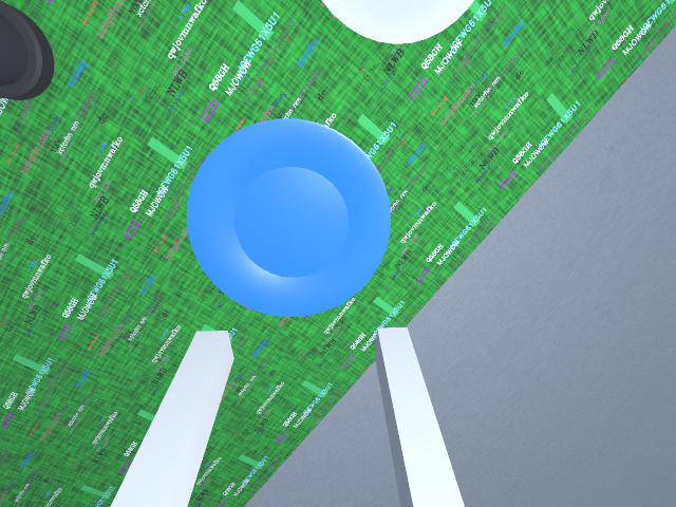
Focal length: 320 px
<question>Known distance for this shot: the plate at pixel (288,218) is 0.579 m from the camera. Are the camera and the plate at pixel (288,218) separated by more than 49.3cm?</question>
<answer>yes</answer>
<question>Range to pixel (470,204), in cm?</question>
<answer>62cm</answer>
